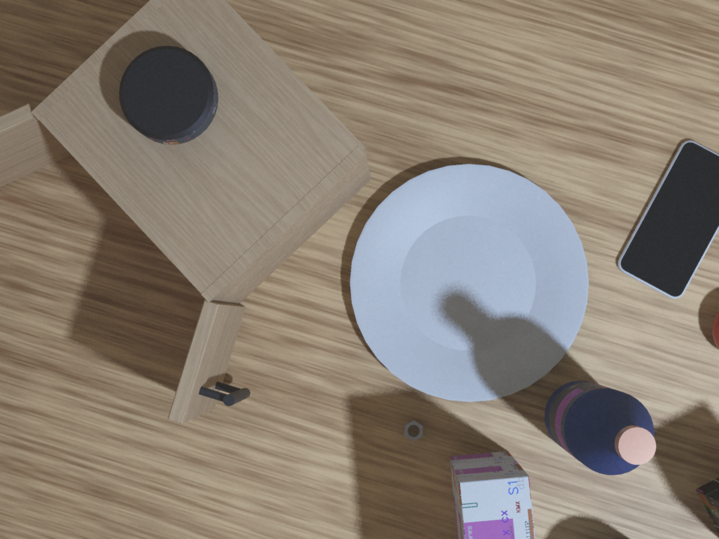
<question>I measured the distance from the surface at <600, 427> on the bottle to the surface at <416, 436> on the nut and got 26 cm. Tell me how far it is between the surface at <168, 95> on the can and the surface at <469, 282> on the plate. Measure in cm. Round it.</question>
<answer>It comes to 38 cm.</answer>
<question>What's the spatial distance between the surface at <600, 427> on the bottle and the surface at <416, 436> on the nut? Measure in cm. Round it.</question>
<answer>It comes to 26 cm.</answer>
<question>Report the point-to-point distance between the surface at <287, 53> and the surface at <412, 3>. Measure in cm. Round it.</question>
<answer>Straight line: 14 cm.</answer>
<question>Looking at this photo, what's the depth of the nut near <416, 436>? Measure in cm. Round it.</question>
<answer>120 cm.</answer>
